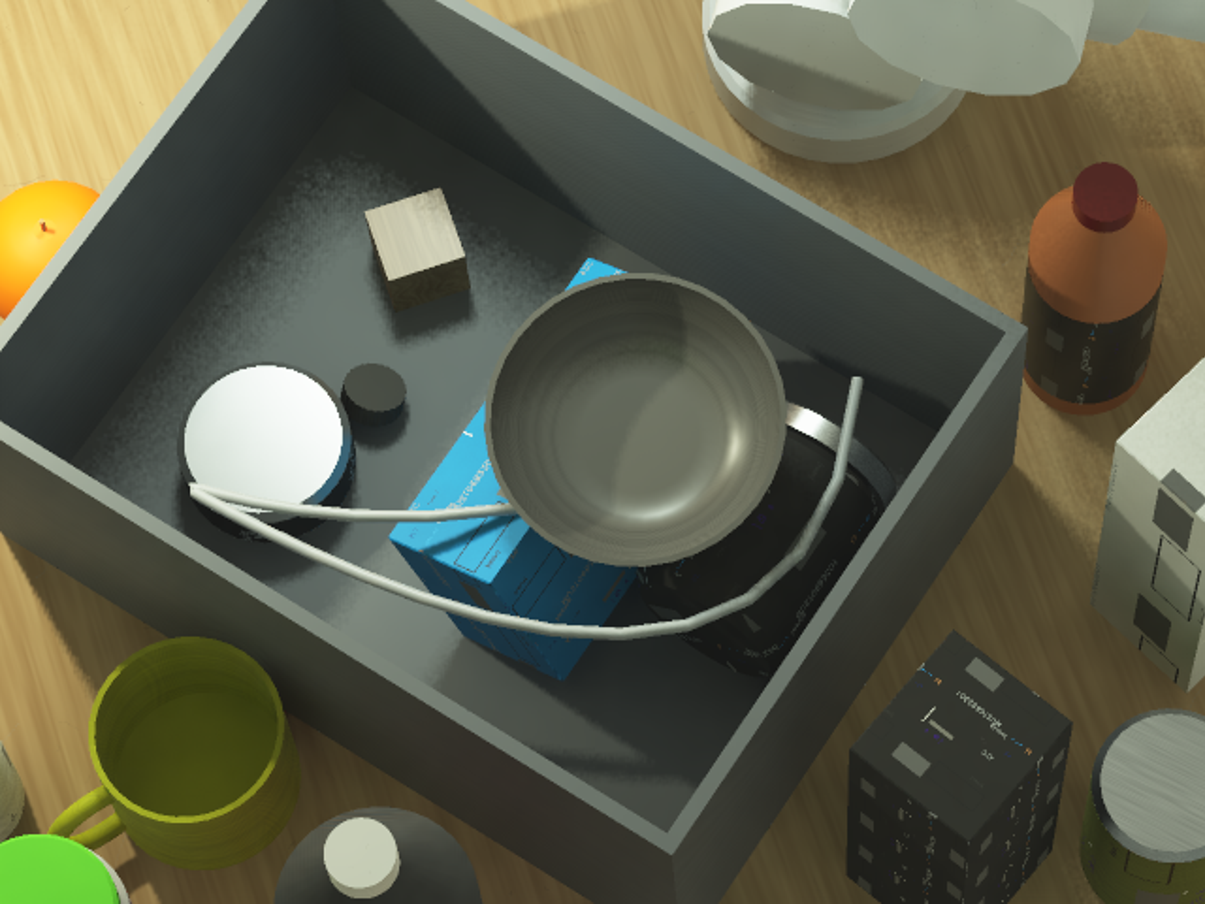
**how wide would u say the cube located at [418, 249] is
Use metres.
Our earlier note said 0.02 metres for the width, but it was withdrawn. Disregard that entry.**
It measures about 0.04 metres.

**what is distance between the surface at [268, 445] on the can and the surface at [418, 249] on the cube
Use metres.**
It's about 0.12 metres.

